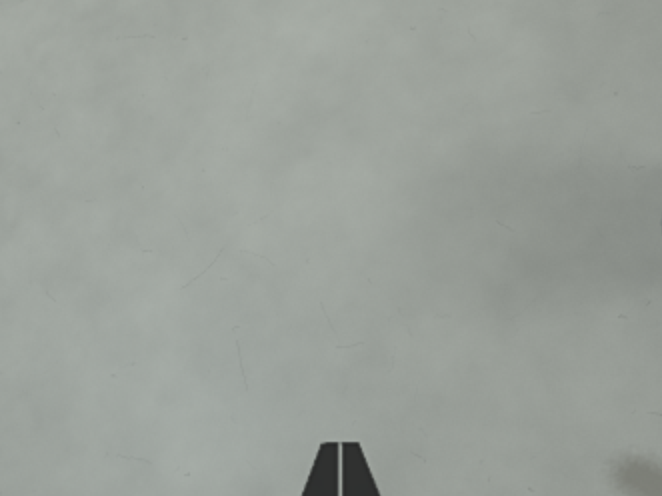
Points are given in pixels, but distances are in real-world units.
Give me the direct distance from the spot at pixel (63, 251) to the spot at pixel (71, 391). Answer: 3.1in
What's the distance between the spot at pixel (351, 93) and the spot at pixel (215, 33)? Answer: 3.7in
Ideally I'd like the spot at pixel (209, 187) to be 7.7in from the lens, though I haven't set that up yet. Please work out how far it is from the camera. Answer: 12.2in
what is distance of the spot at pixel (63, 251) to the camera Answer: 12.7in
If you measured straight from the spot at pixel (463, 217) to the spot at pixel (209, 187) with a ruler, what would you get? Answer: 5.3in
